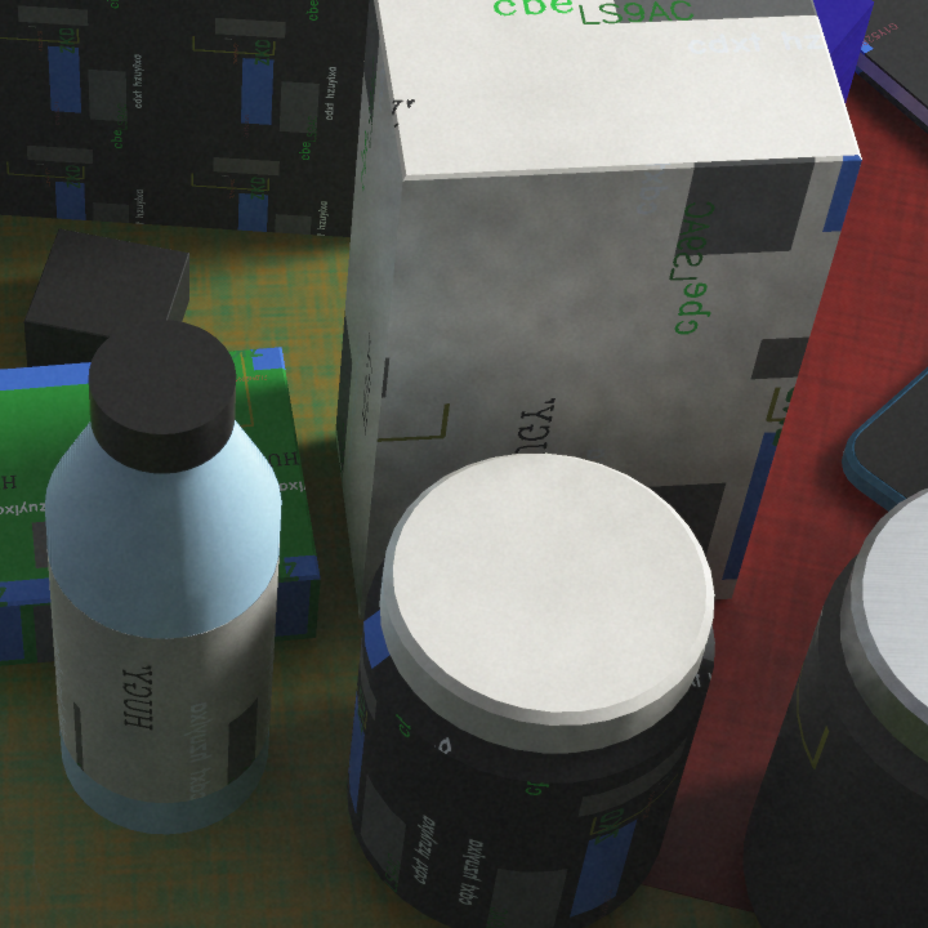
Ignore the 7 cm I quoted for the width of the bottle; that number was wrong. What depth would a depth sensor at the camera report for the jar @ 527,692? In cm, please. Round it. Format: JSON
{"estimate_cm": 54}
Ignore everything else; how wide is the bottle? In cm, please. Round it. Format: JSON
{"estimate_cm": 5}
